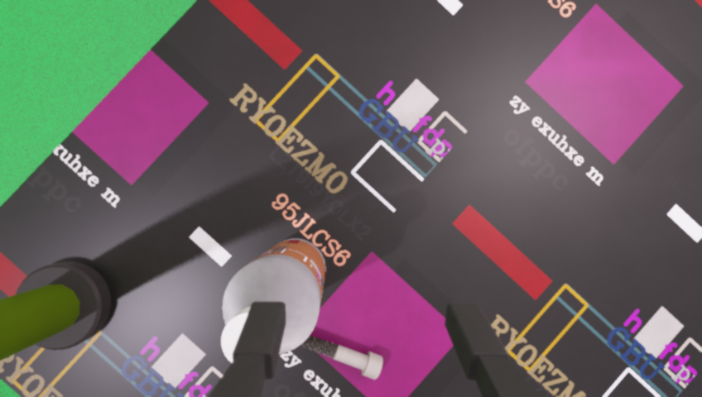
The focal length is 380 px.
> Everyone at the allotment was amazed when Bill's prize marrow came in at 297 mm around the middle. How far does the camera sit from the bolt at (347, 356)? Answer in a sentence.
The bolt at (347, 356) sits 407 mm from the camera.
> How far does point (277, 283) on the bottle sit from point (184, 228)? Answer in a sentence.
A string stretched from point (277, 283) on the bottle to point (184, 228) would measure 221 mm.
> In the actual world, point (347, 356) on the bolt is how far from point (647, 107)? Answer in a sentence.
The 3D distance between point (347, 356) on the bolt and point (647, 107) comes to 444 mm.
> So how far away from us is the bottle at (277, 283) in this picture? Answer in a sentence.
The bottle at (277, 283) has a depth from the camera of 249 mm.
